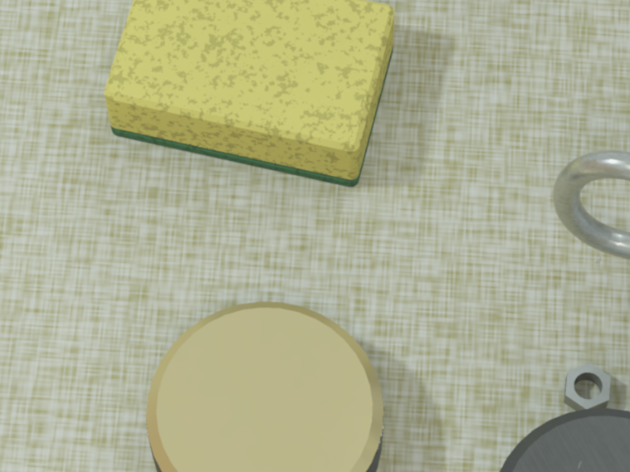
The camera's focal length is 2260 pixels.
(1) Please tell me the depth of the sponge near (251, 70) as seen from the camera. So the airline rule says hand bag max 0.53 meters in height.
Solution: The sponge near (251, 70) is at a depth of 0.86 meters.
